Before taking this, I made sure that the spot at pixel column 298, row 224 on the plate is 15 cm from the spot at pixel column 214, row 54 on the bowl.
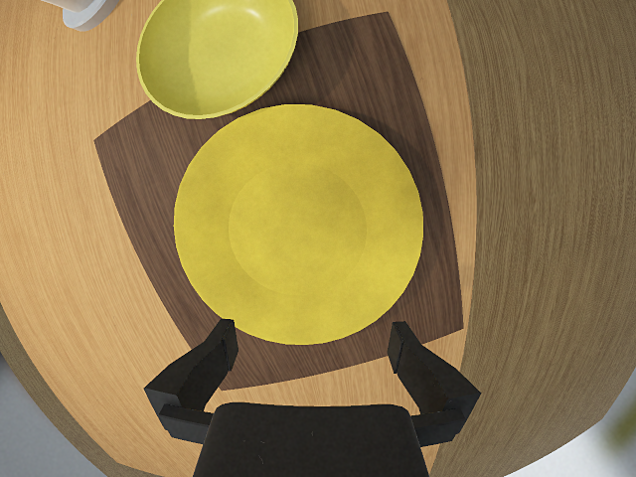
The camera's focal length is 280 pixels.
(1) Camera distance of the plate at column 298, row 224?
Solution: Depth: 21.2 cm.
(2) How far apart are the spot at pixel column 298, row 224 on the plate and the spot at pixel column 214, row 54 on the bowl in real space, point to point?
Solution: It's 15 cm.
